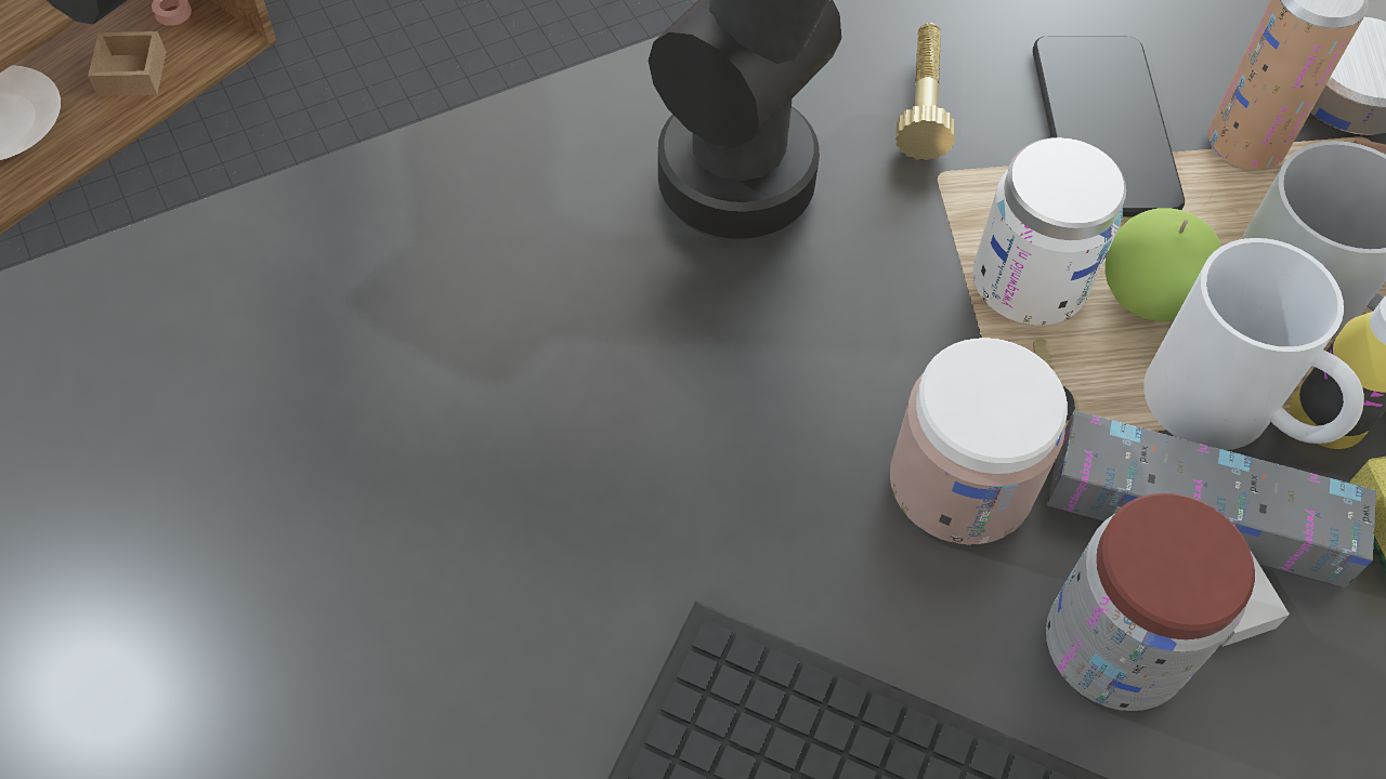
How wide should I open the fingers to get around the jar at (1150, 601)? approx. 7.4 cm
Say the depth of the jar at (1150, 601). approx. 64.3 cm
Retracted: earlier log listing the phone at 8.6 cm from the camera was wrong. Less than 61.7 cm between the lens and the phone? no
